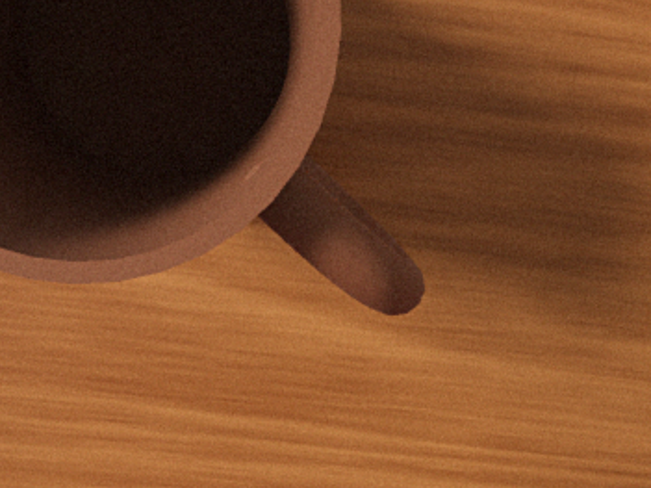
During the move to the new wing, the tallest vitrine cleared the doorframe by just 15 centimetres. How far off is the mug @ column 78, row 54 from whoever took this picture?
19.4 centimetres
